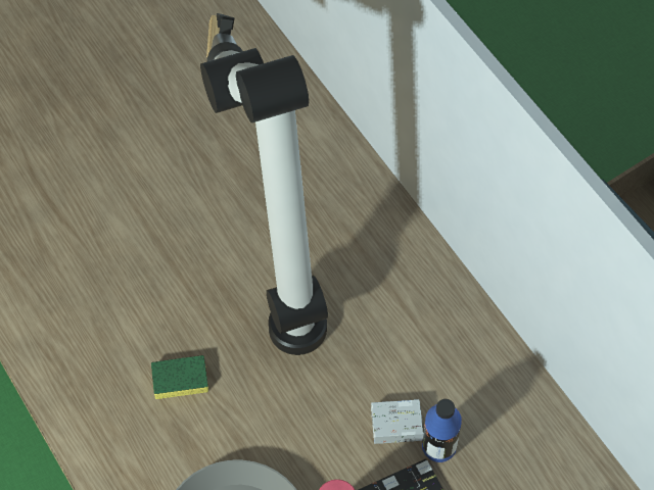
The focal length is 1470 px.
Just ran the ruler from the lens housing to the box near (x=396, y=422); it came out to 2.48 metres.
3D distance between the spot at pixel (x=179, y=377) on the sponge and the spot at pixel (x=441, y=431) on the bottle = 0.47 metres
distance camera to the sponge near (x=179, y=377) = 2.53 metres
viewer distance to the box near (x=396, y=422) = 2.48 metres
